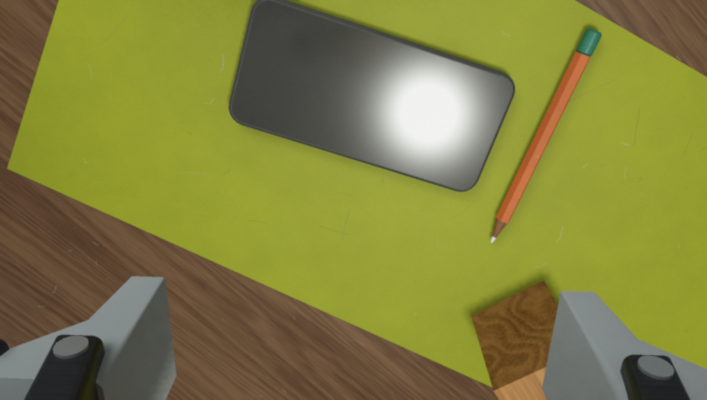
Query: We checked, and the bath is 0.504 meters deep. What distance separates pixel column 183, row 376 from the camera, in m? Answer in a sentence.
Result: Seen from the camera, pixel column 183, row 376 lies at a depth of 0.383 meters.
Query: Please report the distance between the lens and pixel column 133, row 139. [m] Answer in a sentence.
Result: Along the camera's viewing axis, pixel column 133, row 139 is 0.324 meters out.
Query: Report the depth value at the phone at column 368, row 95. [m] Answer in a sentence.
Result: The scene depth at the phone at column 368, row 95 is 0.303 meters.
